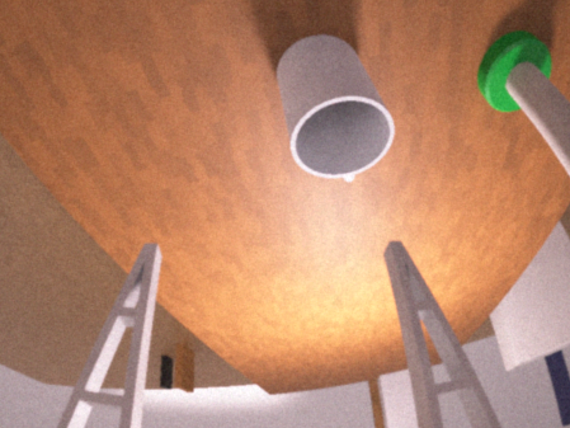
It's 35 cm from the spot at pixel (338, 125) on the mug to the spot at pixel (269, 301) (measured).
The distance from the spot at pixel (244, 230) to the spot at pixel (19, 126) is 24.4 cm.
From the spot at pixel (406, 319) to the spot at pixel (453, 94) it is 25.3 cm.
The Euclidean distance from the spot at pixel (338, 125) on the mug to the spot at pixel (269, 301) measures 35 cm.
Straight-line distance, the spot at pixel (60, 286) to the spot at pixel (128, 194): 162 cm.
